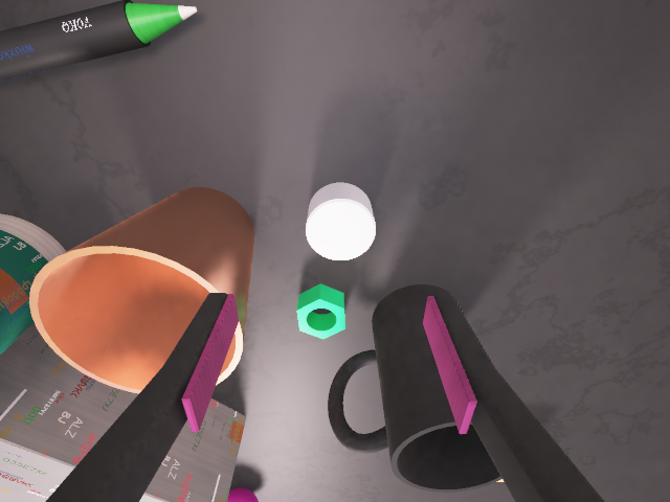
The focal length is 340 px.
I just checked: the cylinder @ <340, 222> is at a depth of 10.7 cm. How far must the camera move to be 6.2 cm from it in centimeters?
Going by the figure you gave, it's 4.5 cm.
